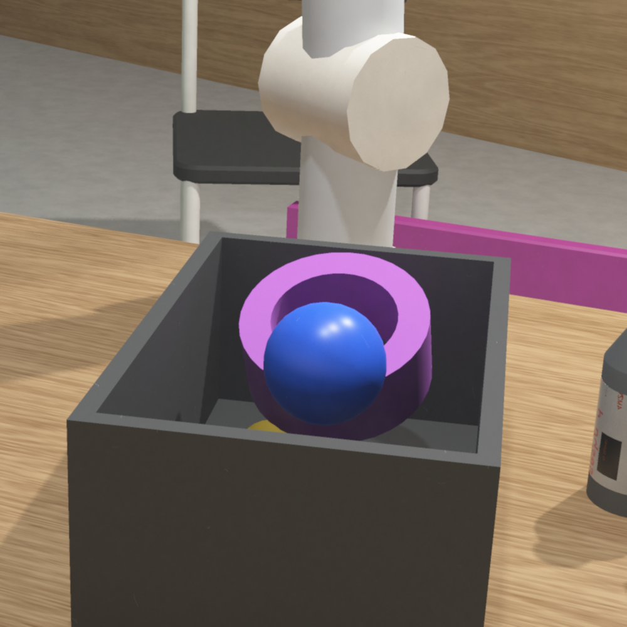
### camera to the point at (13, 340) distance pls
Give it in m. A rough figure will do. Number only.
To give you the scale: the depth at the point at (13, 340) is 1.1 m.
1.1

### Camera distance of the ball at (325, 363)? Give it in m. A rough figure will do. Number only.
0.75

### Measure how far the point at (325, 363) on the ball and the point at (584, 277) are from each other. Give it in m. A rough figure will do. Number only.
1.56

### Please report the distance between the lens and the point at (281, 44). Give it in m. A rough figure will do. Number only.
1.15

